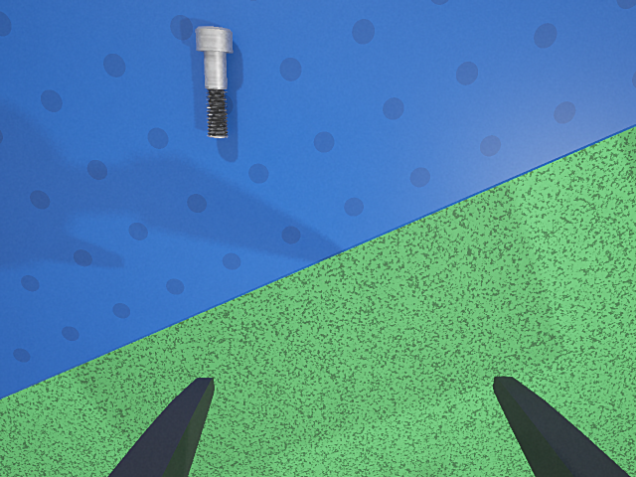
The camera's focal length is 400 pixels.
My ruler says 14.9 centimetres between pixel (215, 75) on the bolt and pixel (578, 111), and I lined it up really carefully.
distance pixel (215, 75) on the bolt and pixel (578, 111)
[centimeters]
It's 14.9 cm.
